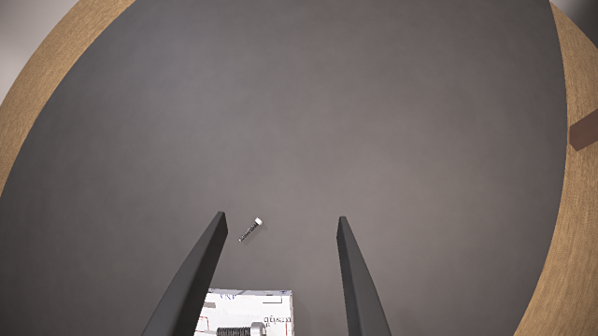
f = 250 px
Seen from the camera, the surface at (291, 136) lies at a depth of 0.236 meters.
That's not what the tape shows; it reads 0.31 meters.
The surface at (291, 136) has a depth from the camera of 0.31 meters.
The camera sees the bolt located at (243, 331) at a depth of 0.202 meters.
